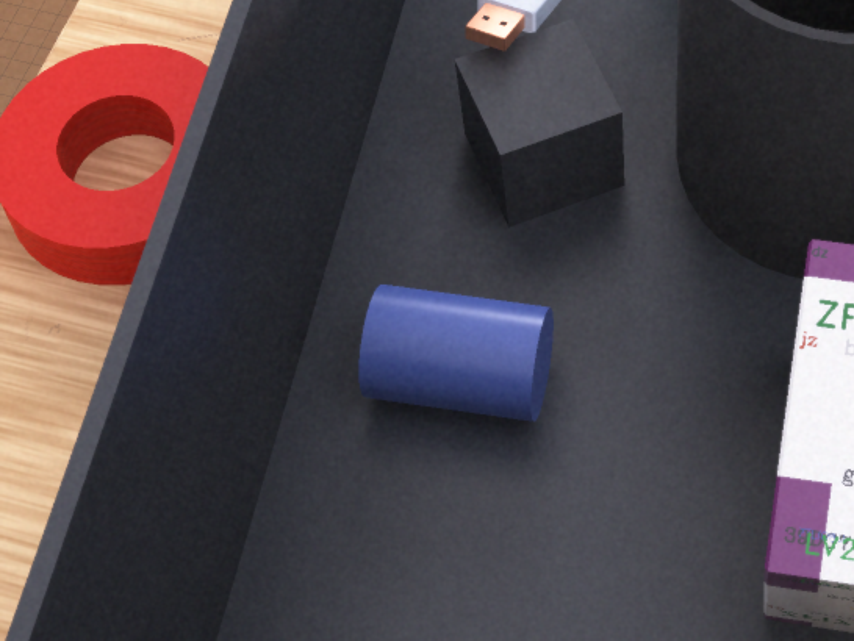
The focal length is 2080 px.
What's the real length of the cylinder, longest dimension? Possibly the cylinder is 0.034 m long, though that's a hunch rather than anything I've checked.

~0.048 m

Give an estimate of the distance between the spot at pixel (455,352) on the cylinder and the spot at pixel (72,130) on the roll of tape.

~0.138 m

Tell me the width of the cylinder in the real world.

~0.028 m

